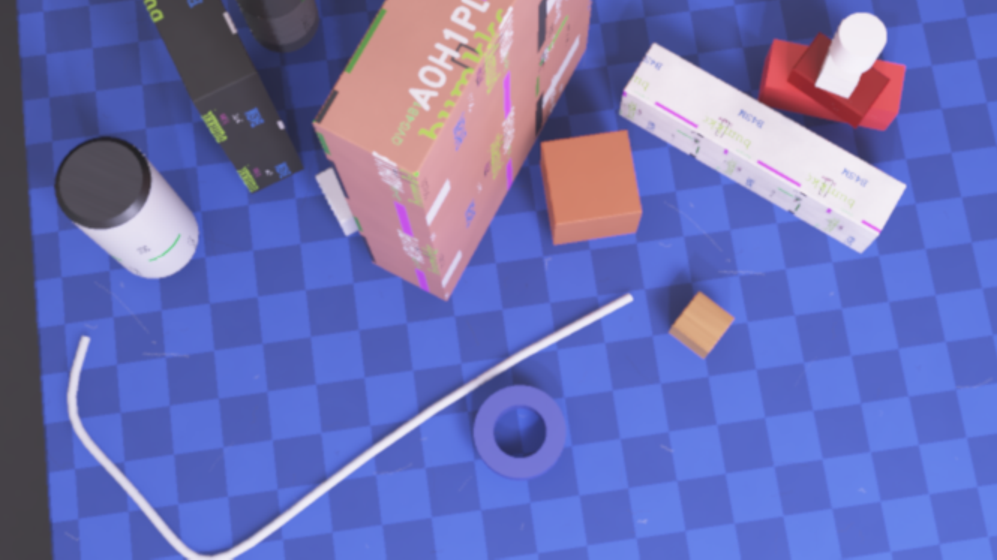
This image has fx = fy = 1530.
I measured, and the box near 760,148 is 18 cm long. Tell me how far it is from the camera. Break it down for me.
Physical size = 18.0 cm, as given
Edge pixels: (633, 76), (885, 220)
Apparent size = sqrt((885 - 633)^2 + (220 - 76)^2) = 290 px
Distance = focal length * physical size / apparent size = 1530 * 18.0 / 290 = 95.0 cm
